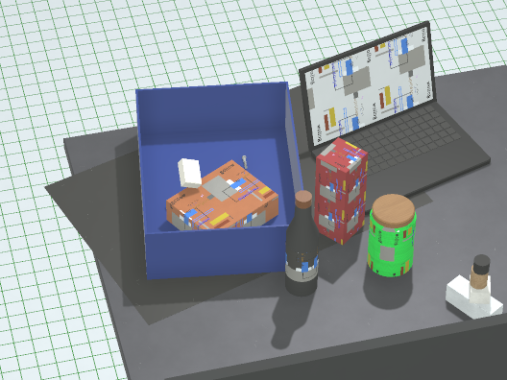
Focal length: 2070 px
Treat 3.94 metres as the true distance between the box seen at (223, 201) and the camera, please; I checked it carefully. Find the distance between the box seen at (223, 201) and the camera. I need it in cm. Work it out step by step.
Depth ≈ 394.0 cm, as given
Answer: 394.0 cm
